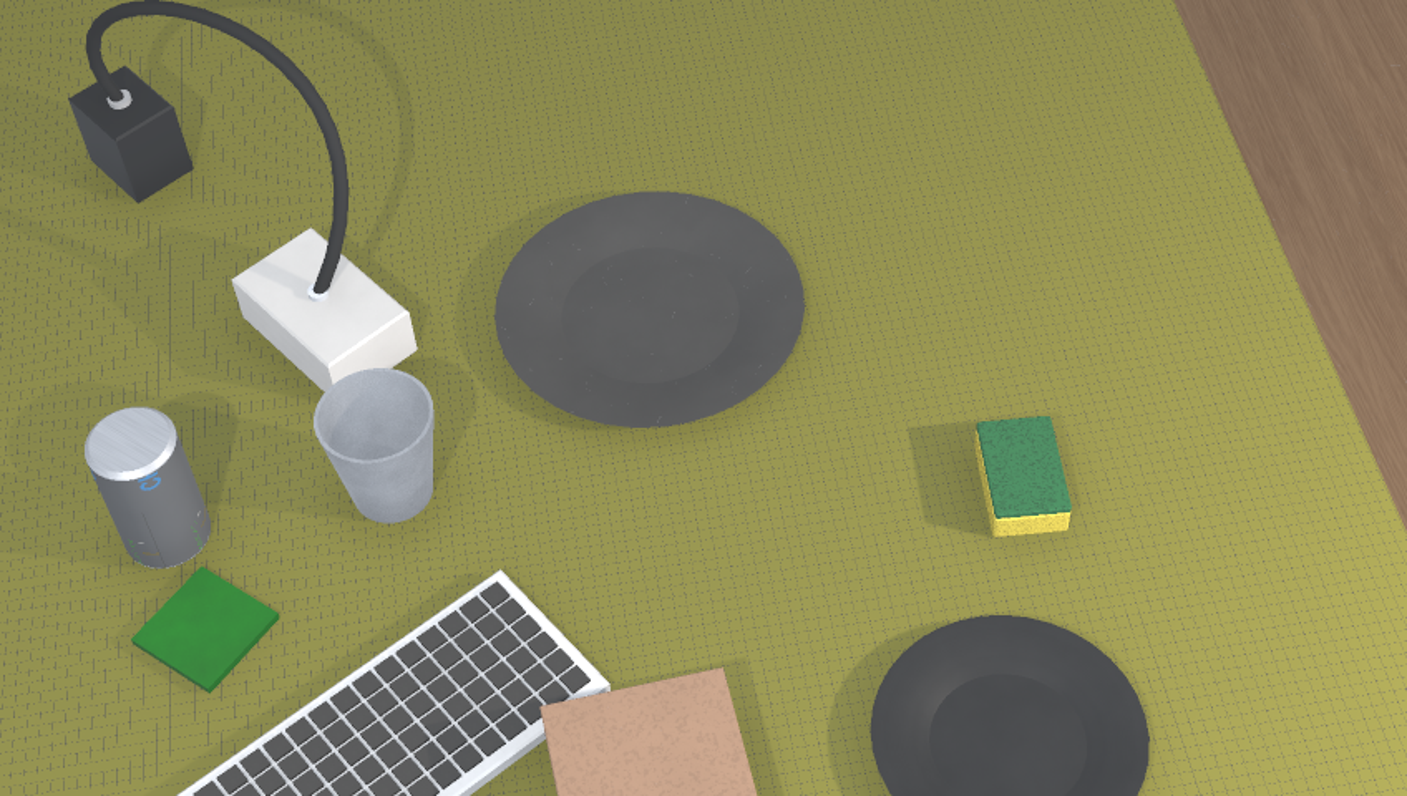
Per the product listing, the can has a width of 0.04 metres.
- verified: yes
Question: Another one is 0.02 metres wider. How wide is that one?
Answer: 0.06 metres

